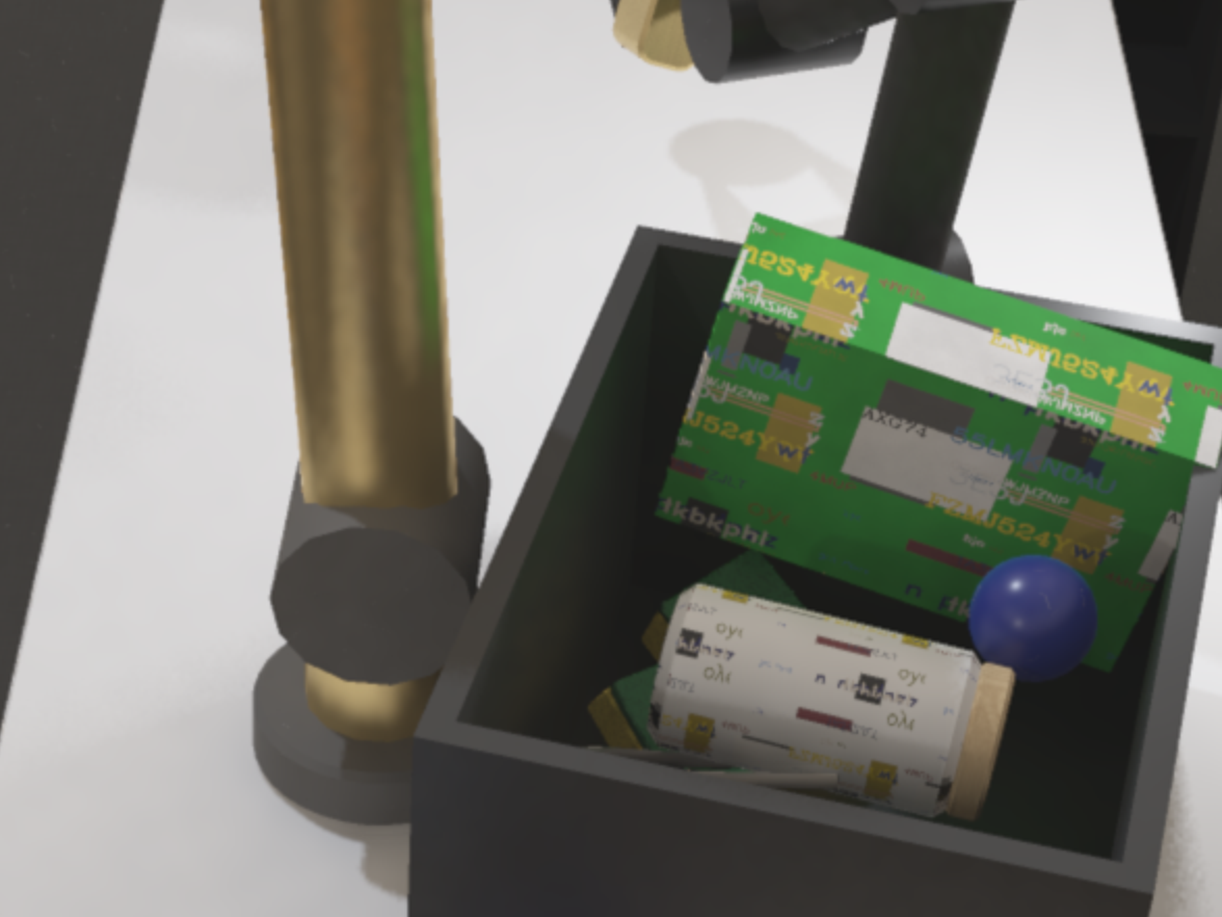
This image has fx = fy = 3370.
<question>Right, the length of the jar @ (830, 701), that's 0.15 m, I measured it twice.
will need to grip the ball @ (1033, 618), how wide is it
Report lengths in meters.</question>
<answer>Approx. 0.06 m.</answer>
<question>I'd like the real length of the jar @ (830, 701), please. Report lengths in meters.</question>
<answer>0.15 m.</answer>
